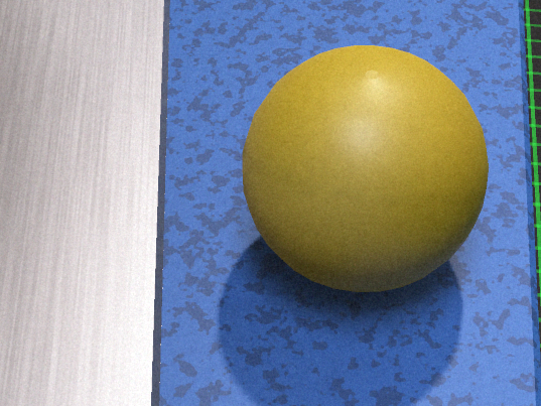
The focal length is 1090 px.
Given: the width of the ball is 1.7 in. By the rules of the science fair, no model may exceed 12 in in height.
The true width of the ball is 1.7 in.
